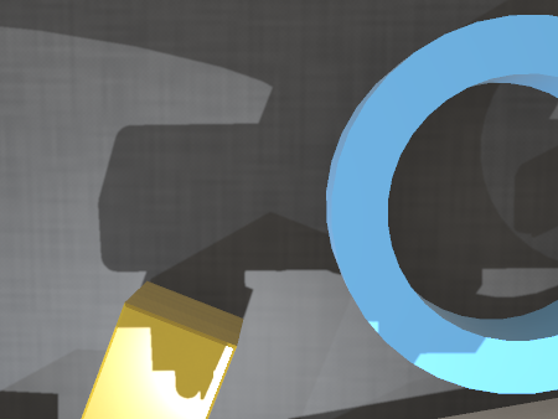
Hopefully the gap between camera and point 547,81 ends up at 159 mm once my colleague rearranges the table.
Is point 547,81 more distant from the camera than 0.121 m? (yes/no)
yes

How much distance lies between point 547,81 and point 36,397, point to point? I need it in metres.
0.191 m

